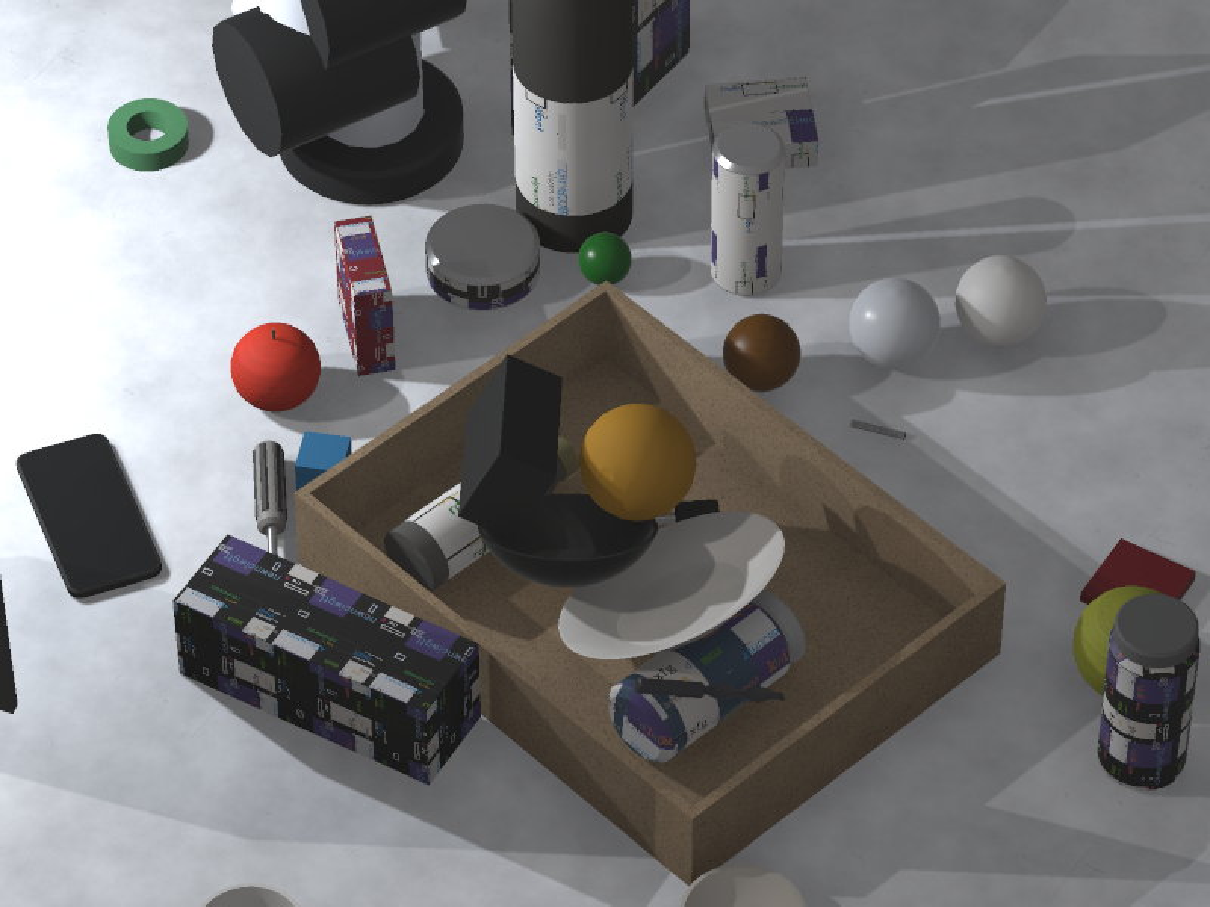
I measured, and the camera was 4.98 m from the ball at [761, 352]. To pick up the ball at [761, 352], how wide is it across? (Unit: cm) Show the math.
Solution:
Depth = 498.0 cm (as stated)
Edges: (723, 352), (799, 352)
Apparent span = 799 - 723 = 76 px
Focal length ≈ 5280 px
True span = depth * apparent span / focal length = 498.0 * 76 / 5280 = 7.2 cm
